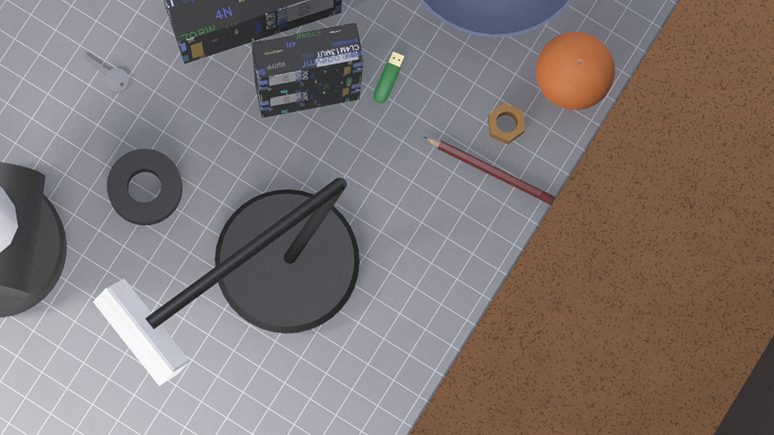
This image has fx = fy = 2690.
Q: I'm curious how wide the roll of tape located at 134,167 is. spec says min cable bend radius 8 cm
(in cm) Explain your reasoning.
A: Depth ≈ 251.4 cm
Edges: (106, 186), (182, 186)
Size in the image = 182 - 106 = 76 px
True size = depth × size in the image / focal length = 251.4 × 76 / 2690 = 7.1 cm
